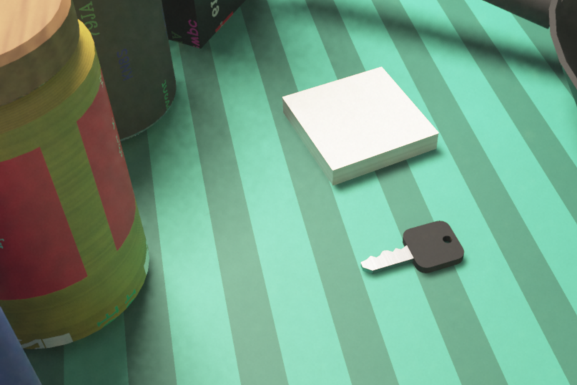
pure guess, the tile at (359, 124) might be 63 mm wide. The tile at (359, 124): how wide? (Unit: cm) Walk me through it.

Depth ~ 35.6 cm
Opposite edges: (304, 142), (413, 103)
Apparent size = sqrt((413 - 304)**2 + (142 - 103)**2) = 116 px
Focal length ~ 750 px
Real size = depth * apparent size / focal length = 35.6 * 116 / 750 = 5.5 cm
